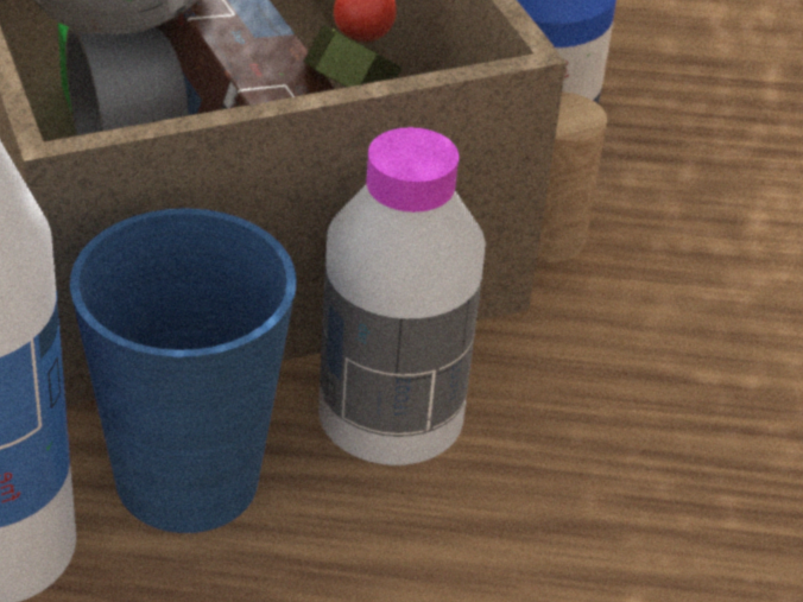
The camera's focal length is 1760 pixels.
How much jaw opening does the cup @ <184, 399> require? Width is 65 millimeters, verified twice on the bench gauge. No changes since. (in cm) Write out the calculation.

True span = 6.5 cm (from the question)
So the width is 6.5 cm.
